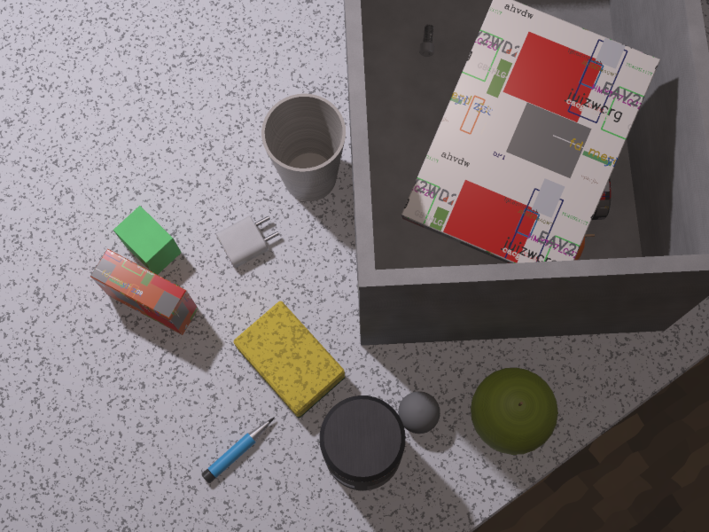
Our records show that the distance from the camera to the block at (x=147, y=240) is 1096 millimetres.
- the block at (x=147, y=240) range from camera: 1096 millimetres
